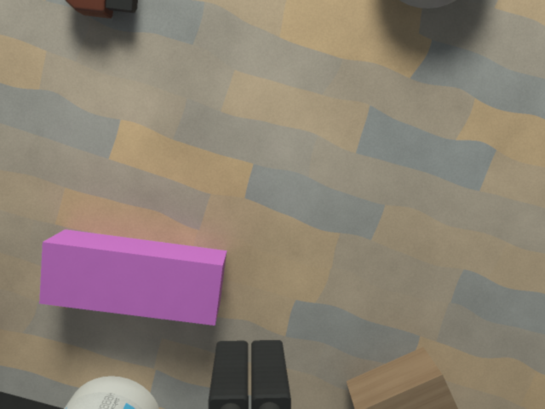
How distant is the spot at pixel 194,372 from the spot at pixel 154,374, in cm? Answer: ~2.2cm
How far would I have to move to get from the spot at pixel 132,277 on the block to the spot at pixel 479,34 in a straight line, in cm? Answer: ~20.1cm
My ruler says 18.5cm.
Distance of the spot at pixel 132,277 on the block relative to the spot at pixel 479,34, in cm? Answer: 18.5cm
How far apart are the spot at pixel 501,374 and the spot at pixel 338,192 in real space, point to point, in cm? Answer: ~12.7cm
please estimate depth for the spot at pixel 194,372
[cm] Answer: ~22.9cm
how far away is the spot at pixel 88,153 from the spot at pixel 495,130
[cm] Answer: ~18.6cm
